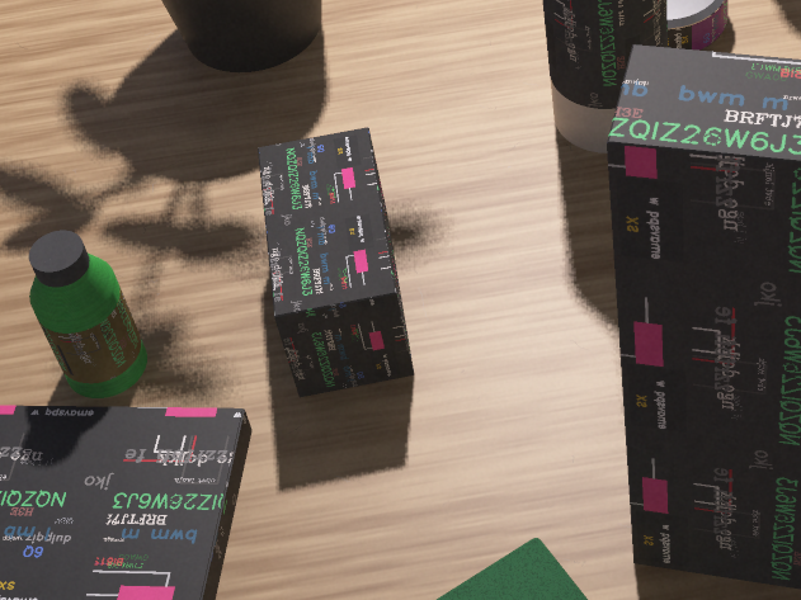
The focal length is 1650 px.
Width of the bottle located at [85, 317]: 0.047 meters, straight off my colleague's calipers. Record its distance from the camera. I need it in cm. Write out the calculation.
True span: about 4.7 cm (as stated)
Opposite edges: (43, 331), (123, 295)
Span in the image = sqrt((123 - 43)^2 + (331 - 295)^2) = 88 px
Distance = focal length * true span / span in the image = 1650 * 4.7 / 88 = 88.1 cm
